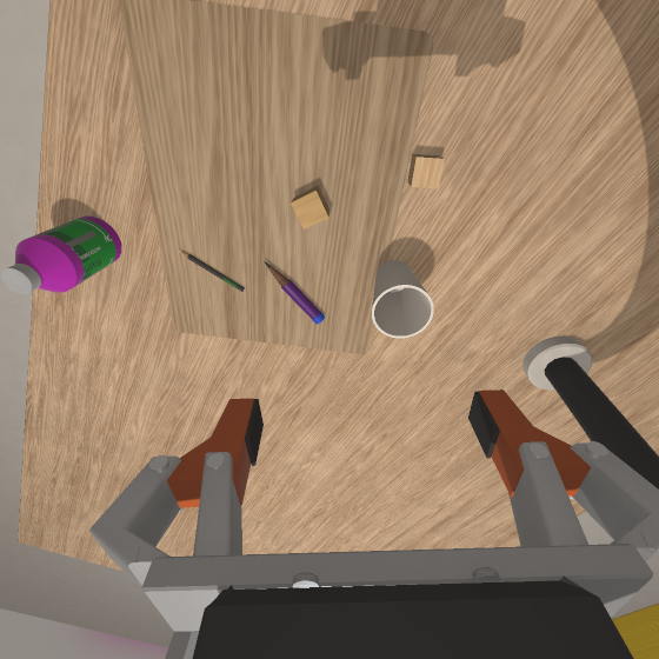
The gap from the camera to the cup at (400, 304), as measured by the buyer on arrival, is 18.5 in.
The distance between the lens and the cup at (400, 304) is 18.5 in.
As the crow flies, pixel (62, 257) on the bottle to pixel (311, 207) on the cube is 11.5 in.
